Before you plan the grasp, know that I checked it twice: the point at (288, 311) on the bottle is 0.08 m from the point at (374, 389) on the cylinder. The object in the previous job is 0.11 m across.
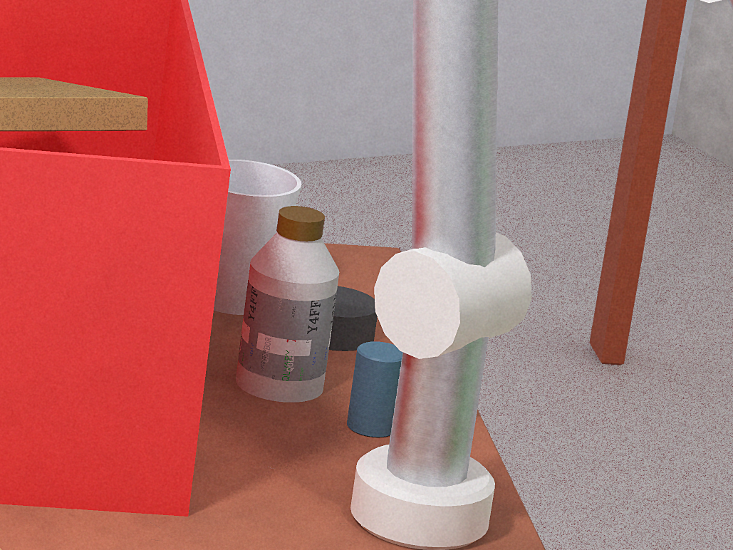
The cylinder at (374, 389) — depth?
2.11 m
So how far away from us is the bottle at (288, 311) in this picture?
2.13 m
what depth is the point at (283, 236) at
2.13 m
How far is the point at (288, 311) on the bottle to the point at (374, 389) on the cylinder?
0.08 m
